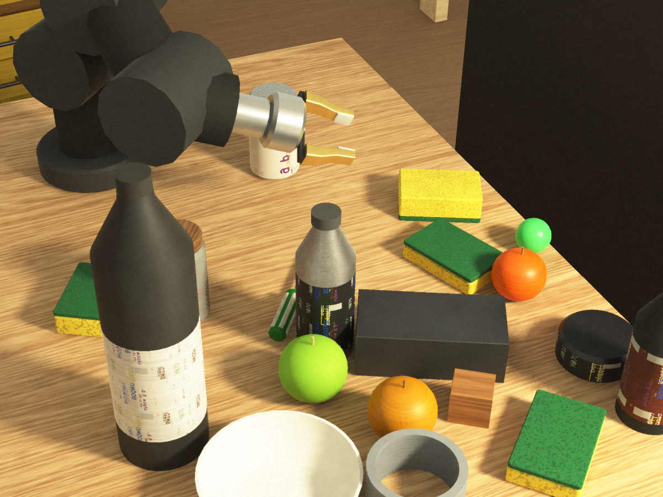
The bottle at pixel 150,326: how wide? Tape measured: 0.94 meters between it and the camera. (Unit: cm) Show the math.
Depth = 94.0 cm (your figure)
Endpoints: (100, 322), (198, 311)
Apparent size = √((198 - 100)² + (322 - 311)²) = 99 px
Focal length ≈ 1080 px
Physical size = depth × apparent size / focal length = 94.0 × 99 / 1080 = 8.6 cm
